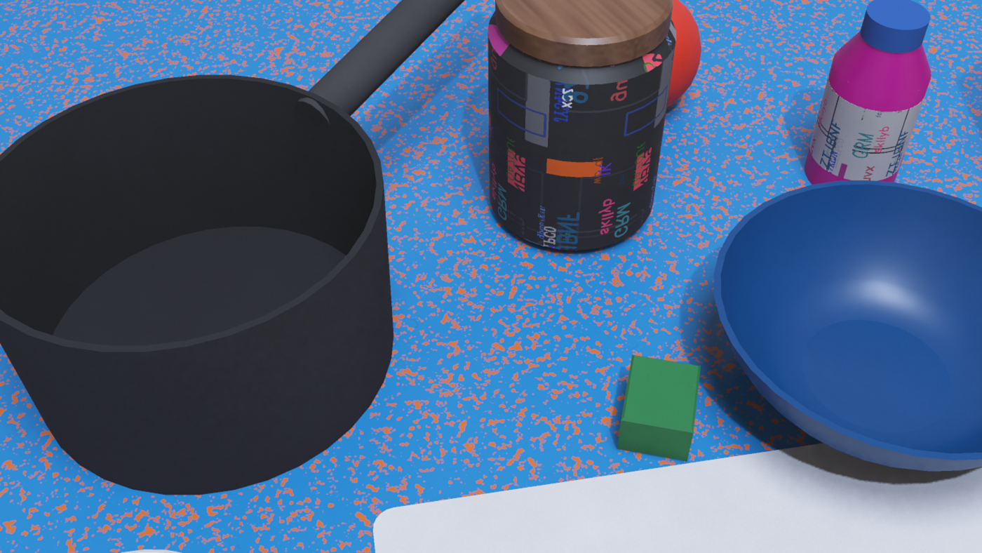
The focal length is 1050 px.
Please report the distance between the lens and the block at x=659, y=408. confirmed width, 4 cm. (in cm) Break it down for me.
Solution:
Real span ≈ 4.0 cm (given)
Edge pixels: (624, 402), (695, 413)
Apparent span = √((695 − 624)² + (413 − 402)²) = 72 px
Depth = focal length × real span / apparent span = 1050 × 4.0 / 72 = 58.3 cm
